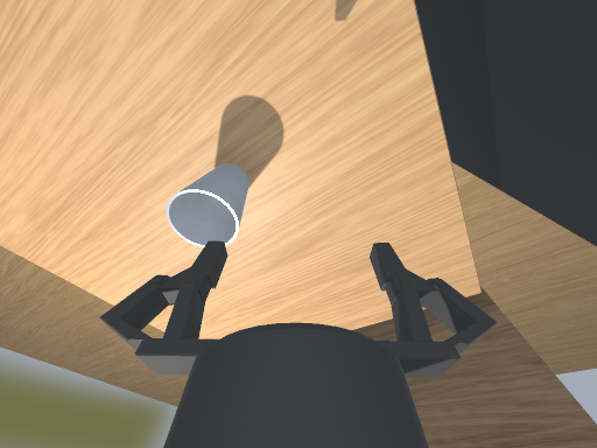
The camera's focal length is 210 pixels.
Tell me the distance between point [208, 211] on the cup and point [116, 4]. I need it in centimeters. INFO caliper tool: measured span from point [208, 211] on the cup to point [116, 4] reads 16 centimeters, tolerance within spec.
16 cm
